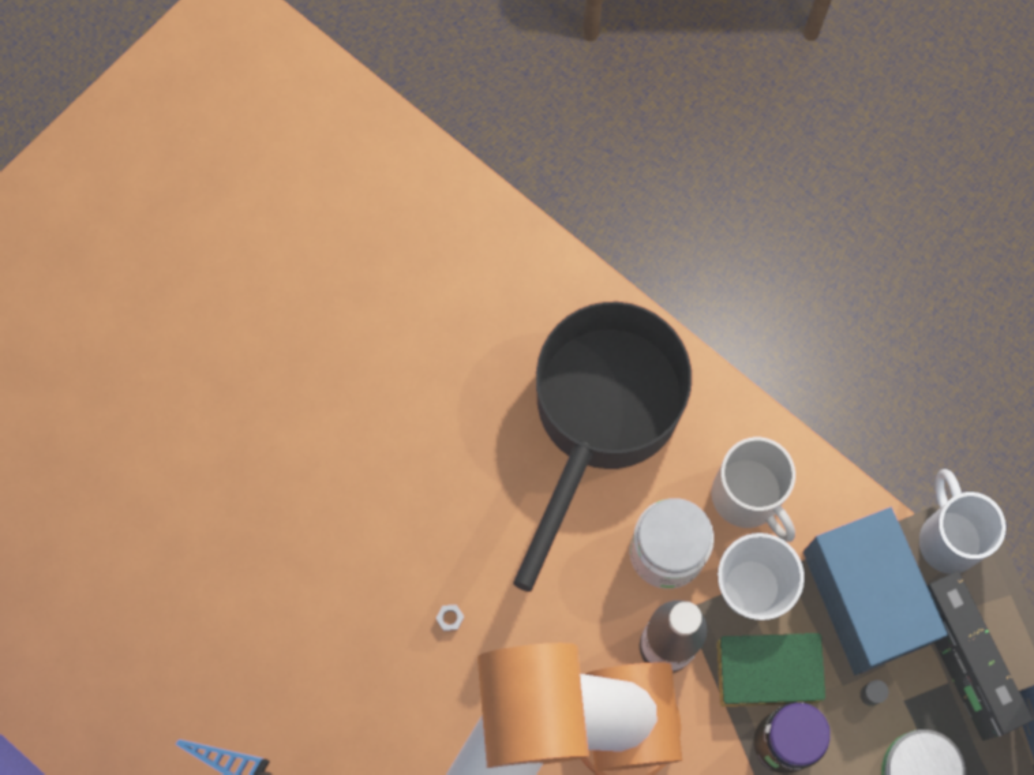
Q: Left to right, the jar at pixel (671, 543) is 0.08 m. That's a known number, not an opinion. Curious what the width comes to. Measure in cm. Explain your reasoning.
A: Real size = 8.0 cm (given)
Answer: 8.0 cm
